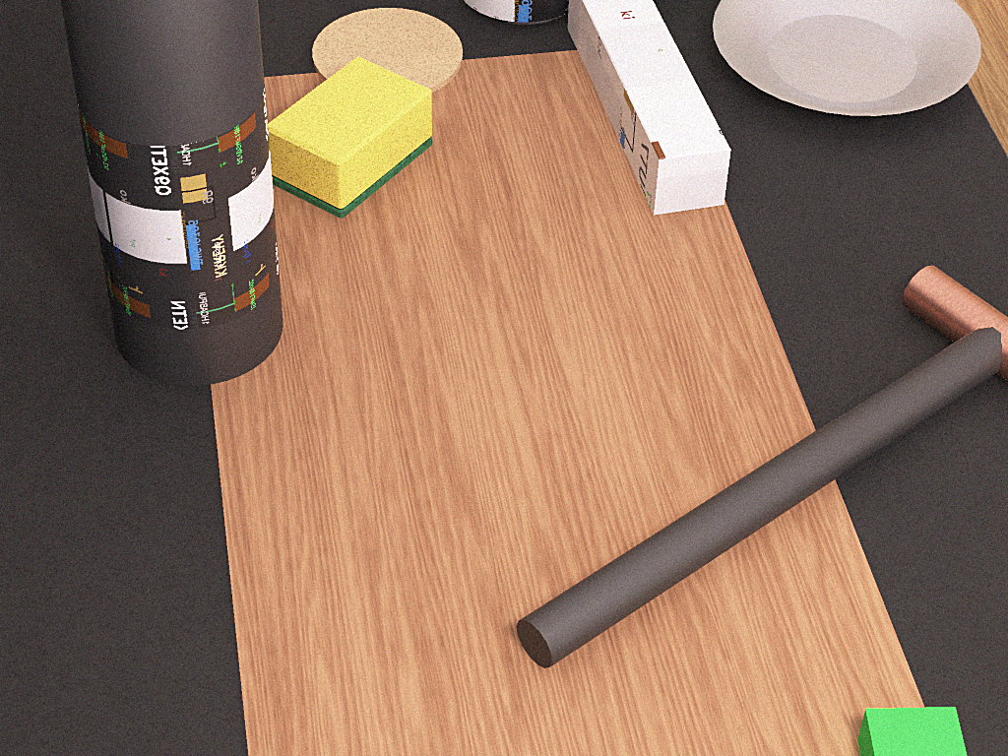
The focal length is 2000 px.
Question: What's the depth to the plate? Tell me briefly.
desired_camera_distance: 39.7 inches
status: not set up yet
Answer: Around 48.6 inches.

